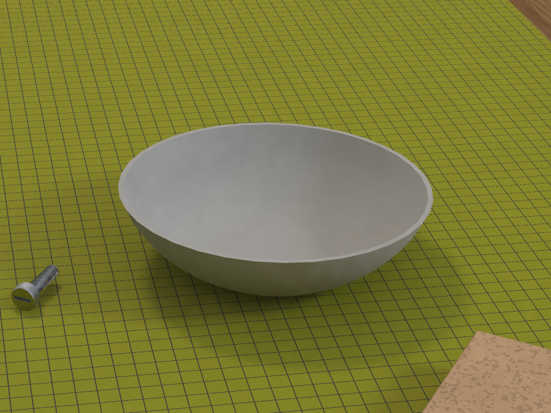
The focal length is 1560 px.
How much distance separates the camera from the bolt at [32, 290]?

33.9 in

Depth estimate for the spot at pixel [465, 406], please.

29.7 in

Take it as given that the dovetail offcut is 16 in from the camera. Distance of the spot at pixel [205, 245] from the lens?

36.7 in

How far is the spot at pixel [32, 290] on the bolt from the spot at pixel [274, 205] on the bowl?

7.2 in

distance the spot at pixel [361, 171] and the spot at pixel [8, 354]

10.3 in

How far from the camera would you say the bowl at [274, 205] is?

38.4 in

